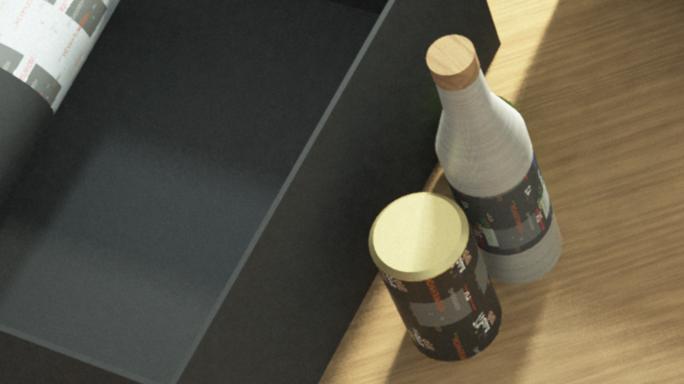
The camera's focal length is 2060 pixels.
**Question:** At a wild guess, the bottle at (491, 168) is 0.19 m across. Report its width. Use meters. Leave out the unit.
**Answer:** 0.06

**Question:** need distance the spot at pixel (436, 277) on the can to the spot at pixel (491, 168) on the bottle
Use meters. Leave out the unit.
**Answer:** 0.08

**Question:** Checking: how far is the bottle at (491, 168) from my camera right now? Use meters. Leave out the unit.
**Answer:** 1.31

